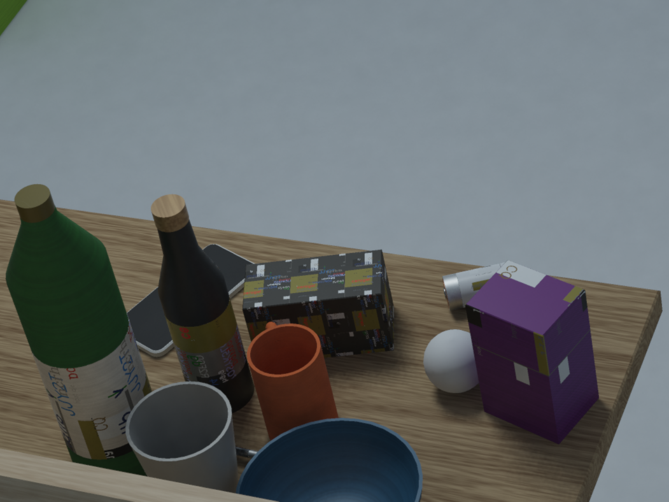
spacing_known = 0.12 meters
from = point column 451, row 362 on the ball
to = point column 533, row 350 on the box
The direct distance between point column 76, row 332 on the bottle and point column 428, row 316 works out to 0.39 meters.
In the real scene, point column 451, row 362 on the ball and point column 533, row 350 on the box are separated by 0.12 meters, point to point.
